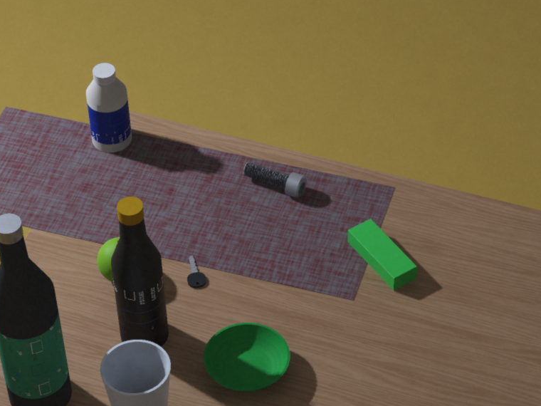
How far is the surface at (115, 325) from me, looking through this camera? 2.09m
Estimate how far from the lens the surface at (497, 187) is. 3.56m
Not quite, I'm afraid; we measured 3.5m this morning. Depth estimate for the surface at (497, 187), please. 3.5m
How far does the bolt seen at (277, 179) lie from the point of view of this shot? 2.19m
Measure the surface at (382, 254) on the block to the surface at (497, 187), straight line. 1.45m
